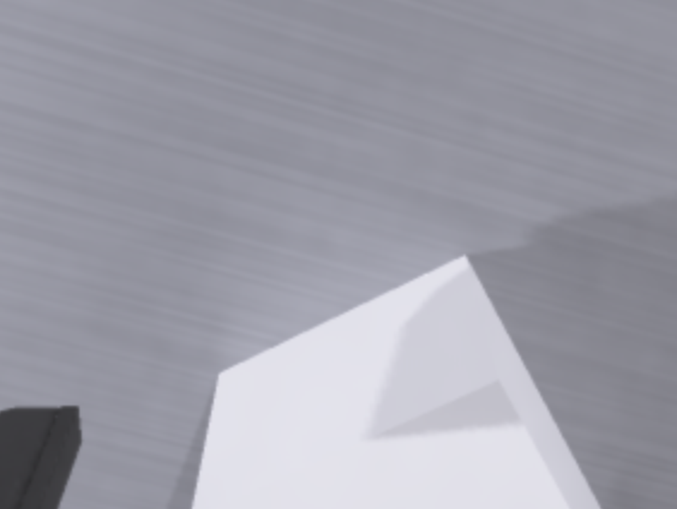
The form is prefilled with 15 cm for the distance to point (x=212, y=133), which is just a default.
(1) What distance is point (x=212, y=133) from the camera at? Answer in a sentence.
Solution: Point (x=212, y=133) has a depth from the camera of 12 cm.
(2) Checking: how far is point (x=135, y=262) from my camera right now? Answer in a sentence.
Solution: The distance between the lens and point (x=135, y=262) is 12 cm.
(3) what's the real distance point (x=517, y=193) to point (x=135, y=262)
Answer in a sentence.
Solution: Going straight from point (x=517, y=193) to point (x=135, y=262) covers 4 cm.
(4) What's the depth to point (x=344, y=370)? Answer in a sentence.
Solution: Point (x=344, y=370) is at a depth of 11 cm.
